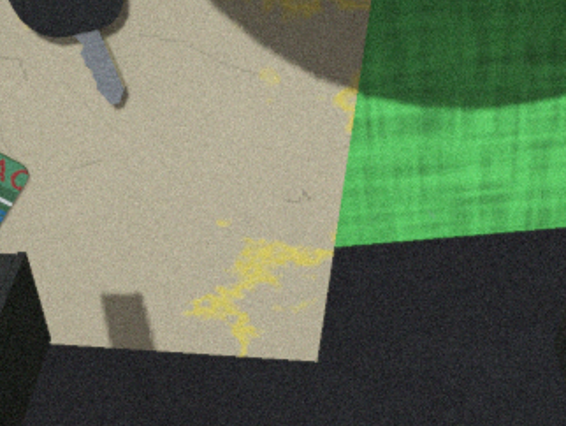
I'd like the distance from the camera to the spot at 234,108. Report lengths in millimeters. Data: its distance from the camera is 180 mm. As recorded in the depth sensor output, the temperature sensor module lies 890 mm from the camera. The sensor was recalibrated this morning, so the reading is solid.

180

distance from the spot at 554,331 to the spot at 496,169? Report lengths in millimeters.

1025

